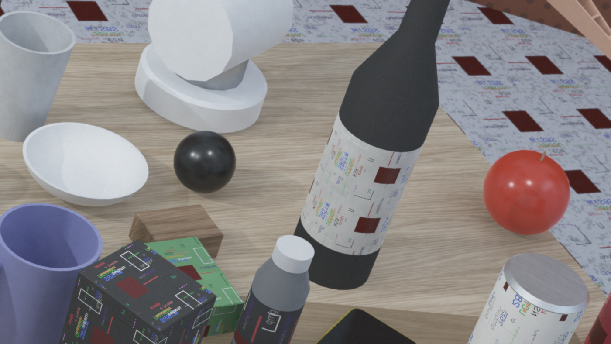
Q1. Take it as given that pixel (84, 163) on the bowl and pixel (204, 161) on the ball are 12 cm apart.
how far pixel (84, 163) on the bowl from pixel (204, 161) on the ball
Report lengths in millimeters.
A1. 120

